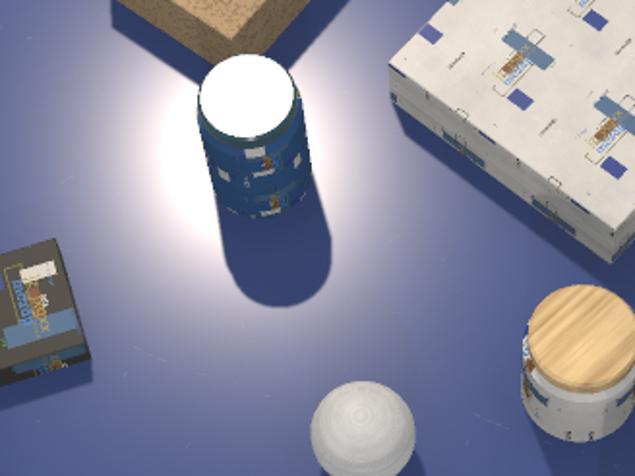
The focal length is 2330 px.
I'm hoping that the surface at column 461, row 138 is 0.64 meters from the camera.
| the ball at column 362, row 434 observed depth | 1.45 meters |
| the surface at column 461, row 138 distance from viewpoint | 1.58 meters |
